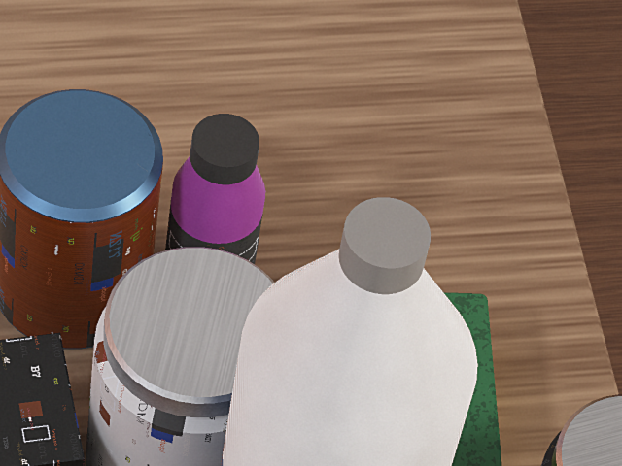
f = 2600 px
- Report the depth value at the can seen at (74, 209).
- 1131 millimeters.
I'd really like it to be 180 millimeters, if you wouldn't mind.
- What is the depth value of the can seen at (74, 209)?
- 1131 millimeters.
